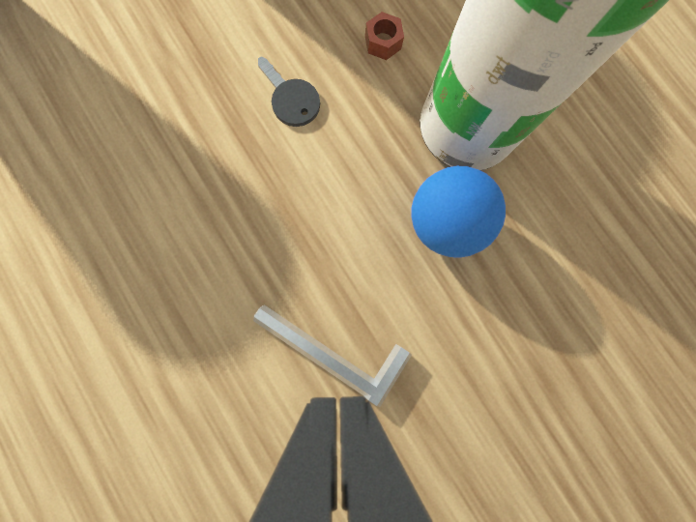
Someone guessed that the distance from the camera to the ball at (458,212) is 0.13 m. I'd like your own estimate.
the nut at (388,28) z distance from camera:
0.21 m
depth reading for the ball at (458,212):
0.16 m
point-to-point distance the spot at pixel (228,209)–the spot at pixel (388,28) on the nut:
0.13 m
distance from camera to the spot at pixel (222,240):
0.2 m
